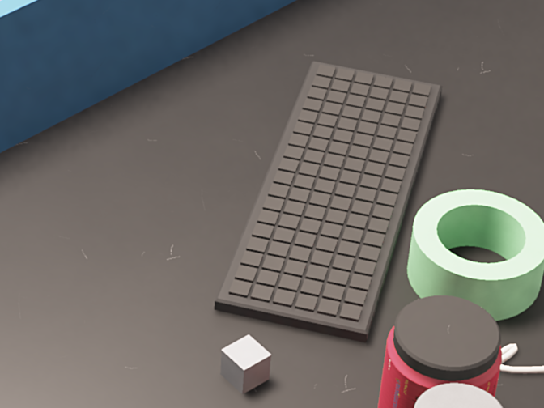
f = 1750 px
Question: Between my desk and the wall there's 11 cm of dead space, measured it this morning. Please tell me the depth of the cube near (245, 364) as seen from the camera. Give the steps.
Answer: True size ≈ 4.1 cm
Endpoints: (223, 376), (267, 351)
Size in the image = √((267 − 223)² + (376 − 351)²) = 51 px
Distance = focal length × true size ÷ size in the image = 1750 × 4.1 ÷ 51 = 140.7 cm
